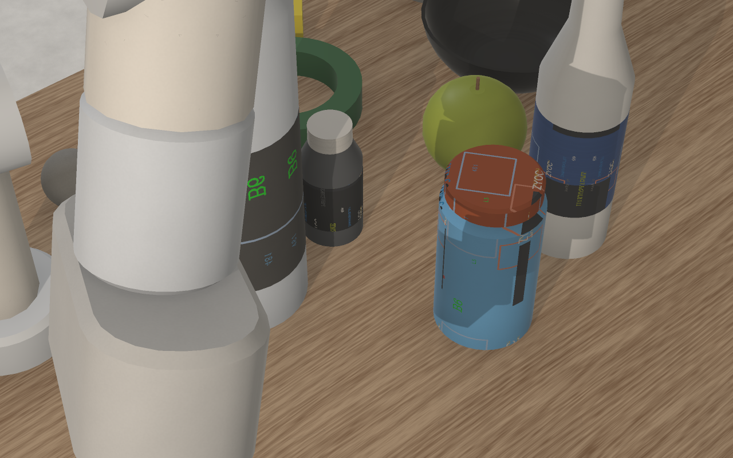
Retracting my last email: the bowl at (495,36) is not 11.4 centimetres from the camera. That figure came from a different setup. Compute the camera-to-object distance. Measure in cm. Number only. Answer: 105.8
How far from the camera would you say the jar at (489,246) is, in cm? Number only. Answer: 75.7
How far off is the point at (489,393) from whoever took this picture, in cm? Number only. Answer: 80.8
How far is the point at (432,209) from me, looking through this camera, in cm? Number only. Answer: 92.3
